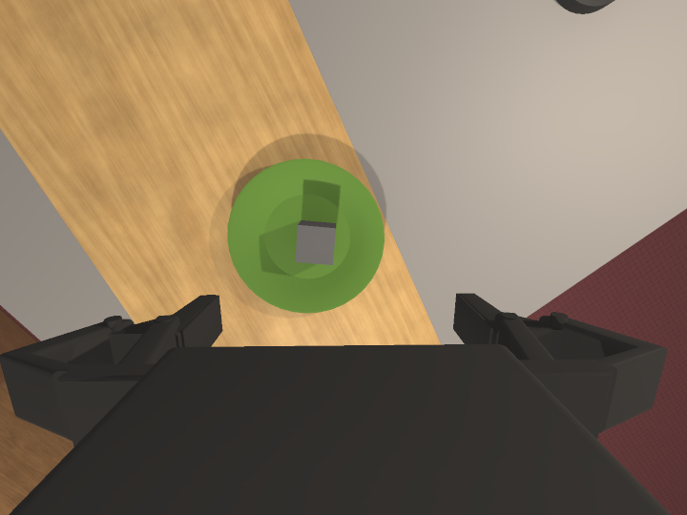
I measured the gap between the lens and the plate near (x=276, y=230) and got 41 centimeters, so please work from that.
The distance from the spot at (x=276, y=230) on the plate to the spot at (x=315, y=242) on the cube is 6.7 centimeters.
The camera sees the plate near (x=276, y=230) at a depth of 41 centimeters.
